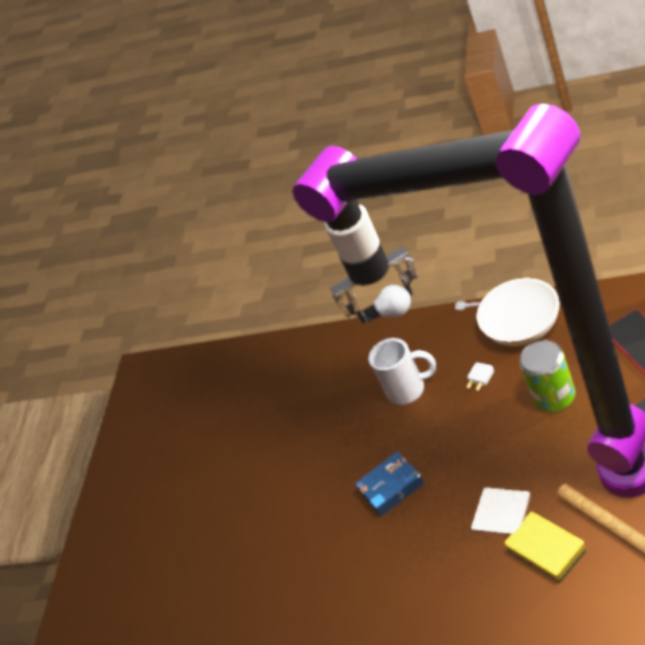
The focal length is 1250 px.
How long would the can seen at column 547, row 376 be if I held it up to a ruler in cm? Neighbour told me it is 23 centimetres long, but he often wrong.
12 cm or so.
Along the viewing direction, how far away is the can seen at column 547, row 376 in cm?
It's roughly 207 cm from the lens.
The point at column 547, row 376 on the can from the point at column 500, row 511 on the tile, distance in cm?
approx 23 cm
